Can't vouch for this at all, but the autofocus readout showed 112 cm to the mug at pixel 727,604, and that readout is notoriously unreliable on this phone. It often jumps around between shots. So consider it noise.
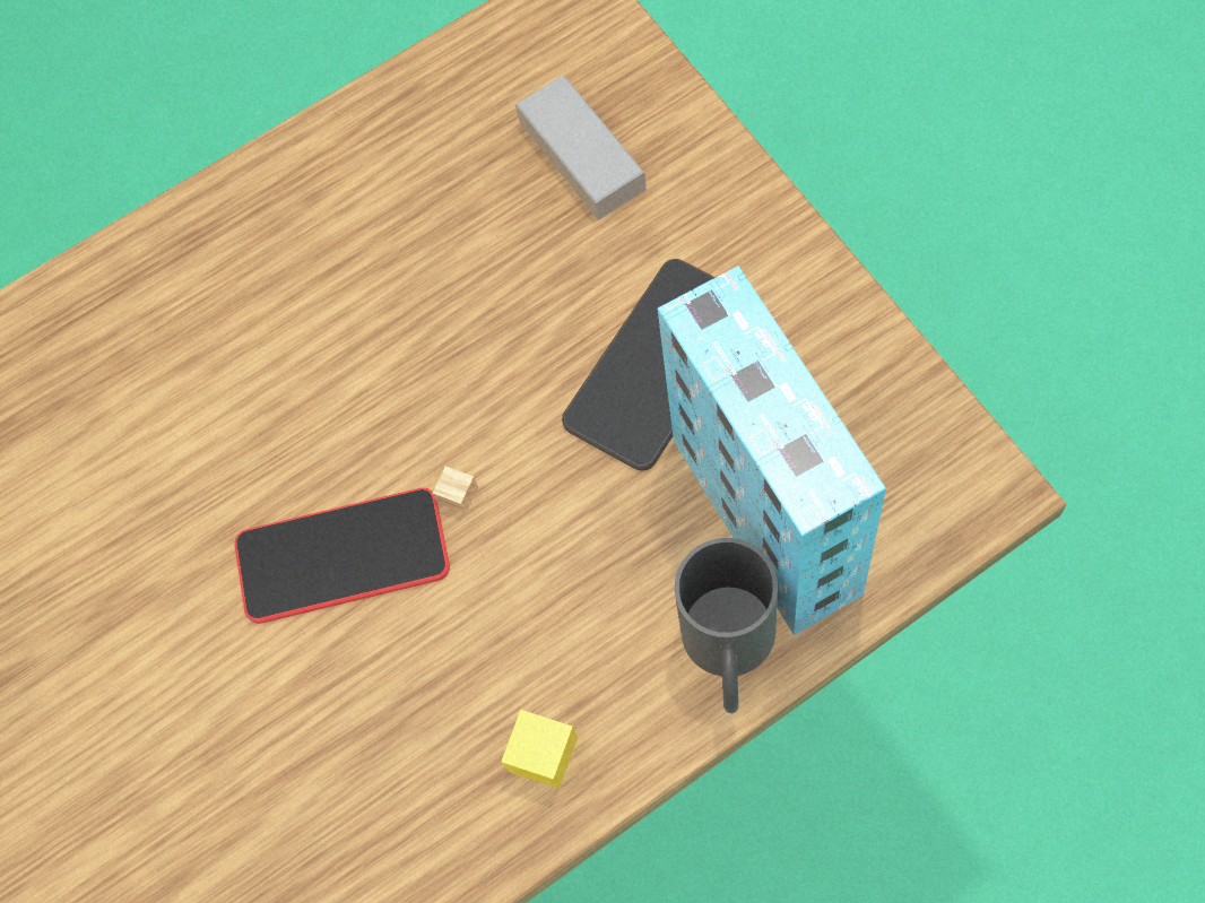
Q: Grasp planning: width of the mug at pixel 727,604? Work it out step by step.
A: Depth ≈ 105.6 cm
Edge pixels: (679, 625), (776, 625)
Apparent size = 776 − 679 = 97 px
Focal length ≈ 1670 px
True size = depth × apparent size ÷ focal length = 105.6 × 97 ÷ 1670 = 6.1 cm
